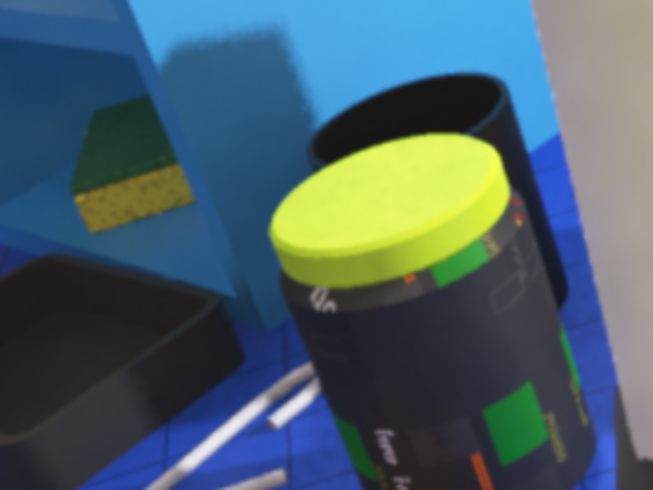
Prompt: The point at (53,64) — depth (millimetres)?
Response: 1004

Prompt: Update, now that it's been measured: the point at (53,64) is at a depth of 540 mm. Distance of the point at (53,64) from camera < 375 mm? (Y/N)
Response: N.

